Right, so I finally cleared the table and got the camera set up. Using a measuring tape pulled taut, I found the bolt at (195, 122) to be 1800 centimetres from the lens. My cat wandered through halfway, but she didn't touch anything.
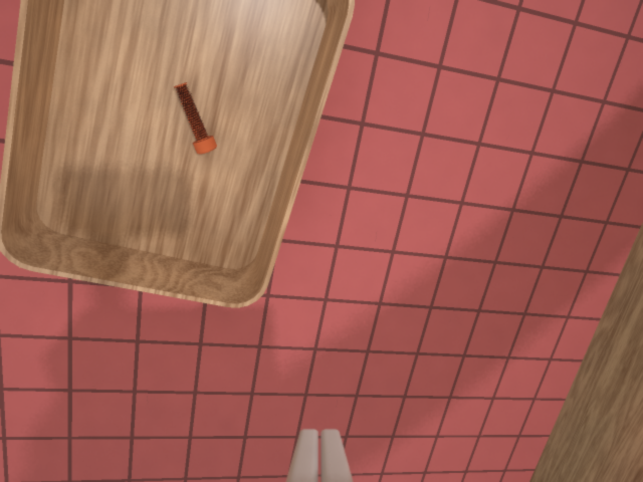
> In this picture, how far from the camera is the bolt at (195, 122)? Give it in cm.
I think there's been a mix-up: it looks like 32.3 centimetres, not 1800 centimetres.
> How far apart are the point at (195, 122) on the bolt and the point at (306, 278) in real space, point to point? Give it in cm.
15.8 centimetres
